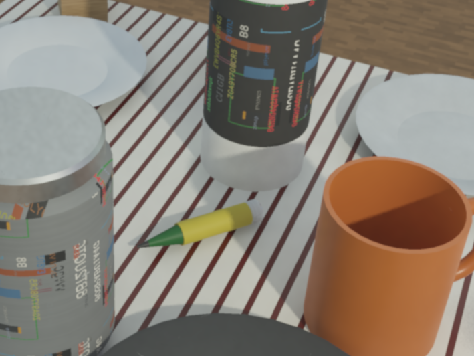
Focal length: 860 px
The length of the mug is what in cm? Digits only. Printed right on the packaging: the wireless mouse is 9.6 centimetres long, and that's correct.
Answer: 11.4
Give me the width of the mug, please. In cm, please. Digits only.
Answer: 8.2
